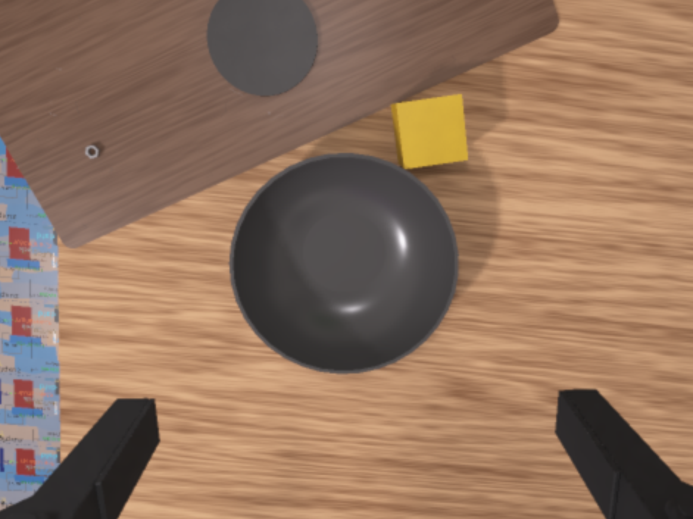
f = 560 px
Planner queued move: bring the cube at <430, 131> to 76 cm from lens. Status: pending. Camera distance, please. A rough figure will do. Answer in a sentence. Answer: It's 41 cm away.
